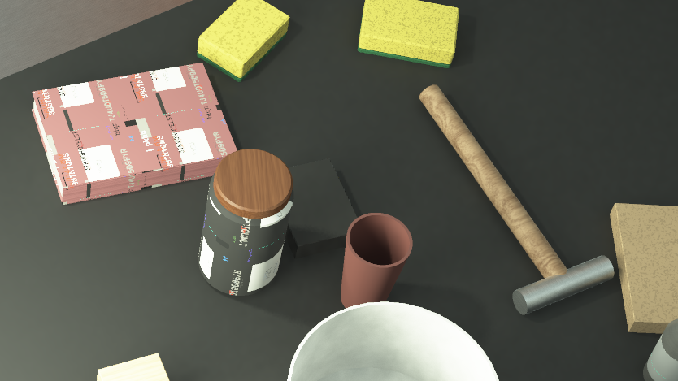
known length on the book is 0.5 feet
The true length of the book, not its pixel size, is 0.5 feet.
